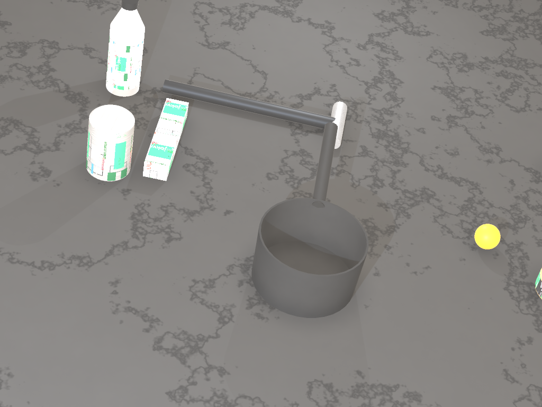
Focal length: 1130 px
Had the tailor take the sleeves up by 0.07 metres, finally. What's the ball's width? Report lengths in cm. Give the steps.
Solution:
Distance from the camera ≈ 187.8 cm
Edges: (476, 242), (498, 230)
Apparent span = √((498 − 476)² + (242 − 230)²) = 25 px
Physical span = distance from the camera × apparent span ÷ focal length = 187.8 × 25 ÷ 1130 = 4.2 cm
